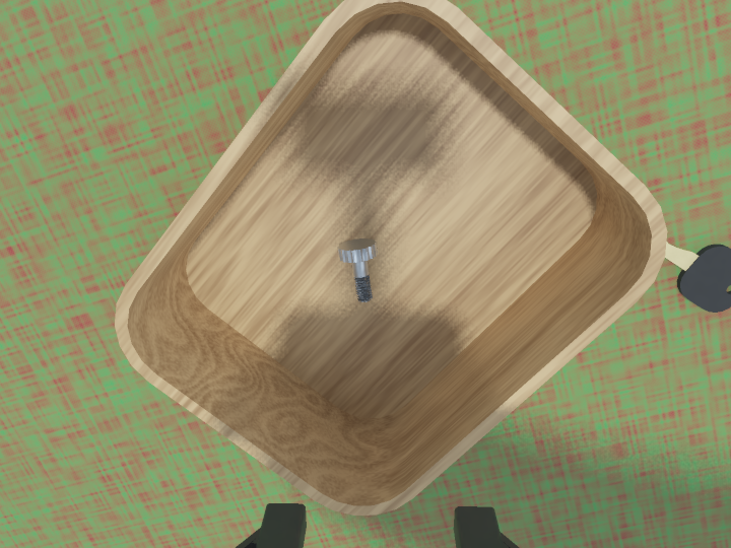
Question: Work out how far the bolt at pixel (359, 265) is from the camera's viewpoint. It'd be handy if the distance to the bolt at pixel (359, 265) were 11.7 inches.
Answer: Approximately 8.8 inches.

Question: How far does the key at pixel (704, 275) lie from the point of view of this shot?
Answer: 8.9 inches.

